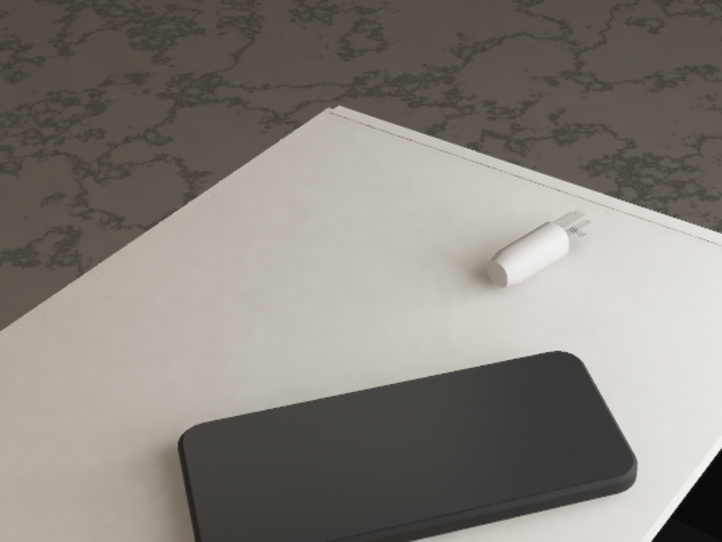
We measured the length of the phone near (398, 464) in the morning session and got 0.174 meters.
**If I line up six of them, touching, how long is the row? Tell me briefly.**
That would be 1.044 meters.

